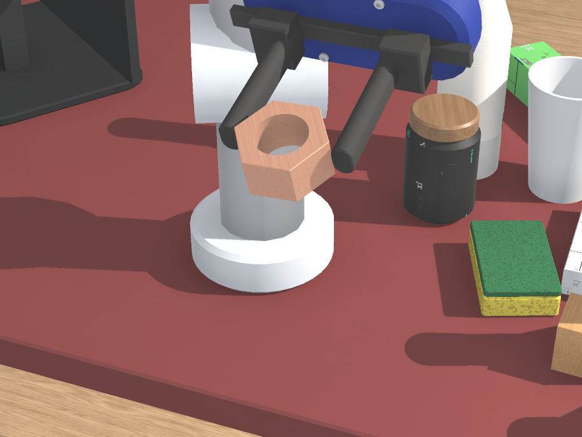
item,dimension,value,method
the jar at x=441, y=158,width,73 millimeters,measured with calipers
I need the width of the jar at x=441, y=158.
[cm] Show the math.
Actual size = 7.3 cm, as given
There's nothing to calculate: the width is 7.3 cm.
